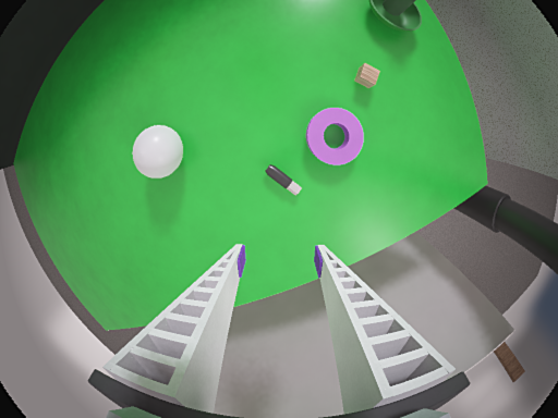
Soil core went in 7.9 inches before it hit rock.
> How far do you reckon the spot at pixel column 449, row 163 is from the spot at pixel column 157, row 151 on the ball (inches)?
16.2
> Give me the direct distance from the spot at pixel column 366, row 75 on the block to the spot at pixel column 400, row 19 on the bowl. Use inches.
5.6
